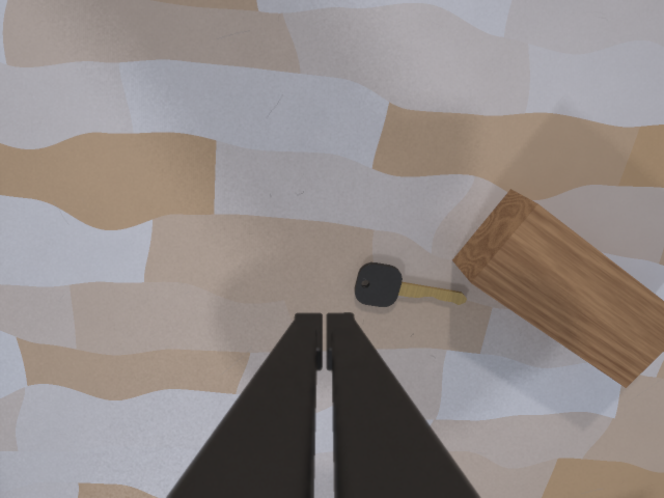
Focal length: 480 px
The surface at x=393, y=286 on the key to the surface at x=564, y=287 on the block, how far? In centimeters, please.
Approximately 7.3 centimetres.
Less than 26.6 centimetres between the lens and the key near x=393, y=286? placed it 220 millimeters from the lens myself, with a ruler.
Yes
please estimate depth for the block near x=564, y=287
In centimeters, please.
That's 20 centimetres.
